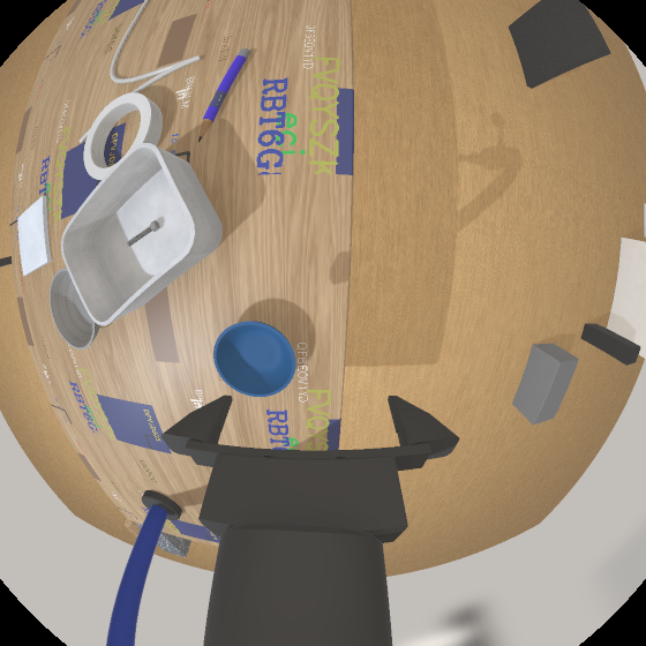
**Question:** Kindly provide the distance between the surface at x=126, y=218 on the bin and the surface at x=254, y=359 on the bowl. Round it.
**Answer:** 8 in.

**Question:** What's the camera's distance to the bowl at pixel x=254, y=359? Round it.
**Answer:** 10 in.

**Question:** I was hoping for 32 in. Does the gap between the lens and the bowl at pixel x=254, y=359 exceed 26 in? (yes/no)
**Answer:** No.

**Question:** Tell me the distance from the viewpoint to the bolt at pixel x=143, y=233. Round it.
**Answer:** 8 in.

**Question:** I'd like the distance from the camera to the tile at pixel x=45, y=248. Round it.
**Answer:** 8 in.

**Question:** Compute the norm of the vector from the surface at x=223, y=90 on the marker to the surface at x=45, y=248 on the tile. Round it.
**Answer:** 12 in.

